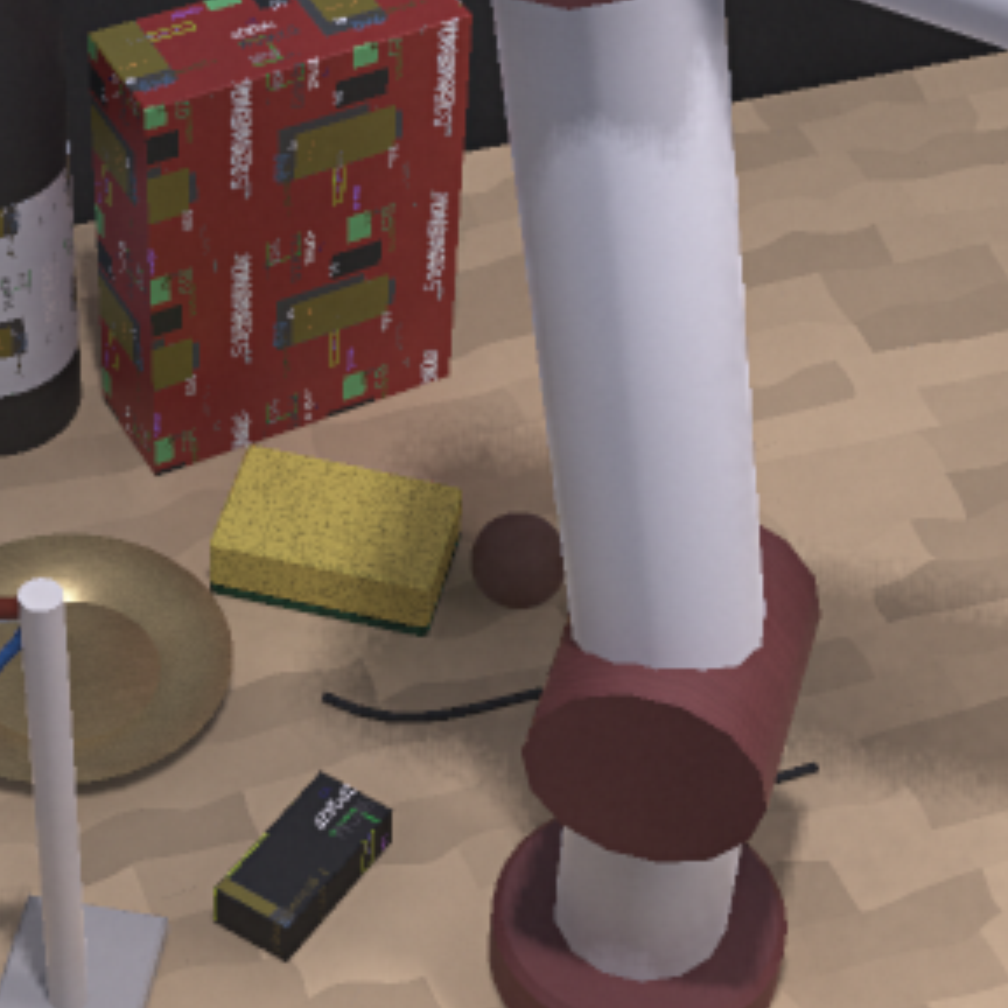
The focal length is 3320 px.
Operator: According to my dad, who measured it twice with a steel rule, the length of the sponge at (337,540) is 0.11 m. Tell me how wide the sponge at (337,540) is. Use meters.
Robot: 0.08 m wide.
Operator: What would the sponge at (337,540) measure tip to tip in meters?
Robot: 0.11 m.
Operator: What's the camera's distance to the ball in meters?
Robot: It's 1.57 m away.
